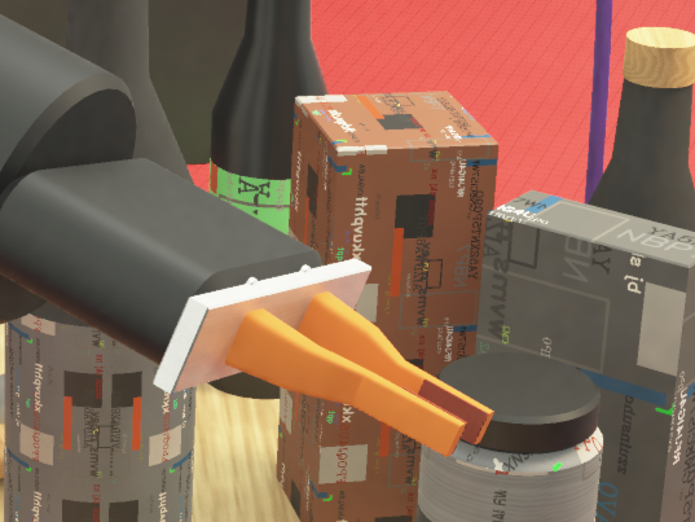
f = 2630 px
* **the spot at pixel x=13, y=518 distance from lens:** 1.038 m.
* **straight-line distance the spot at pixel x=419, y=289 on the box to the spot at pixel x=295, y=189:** 0.077 m.
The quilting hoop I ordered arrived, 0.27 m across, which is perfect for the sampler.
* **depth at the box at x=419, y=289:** 1.119 m.
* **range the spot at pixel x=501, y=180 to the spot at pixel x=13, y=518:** 0.637 m.
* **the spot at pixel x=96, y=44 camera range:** 0.972 m.
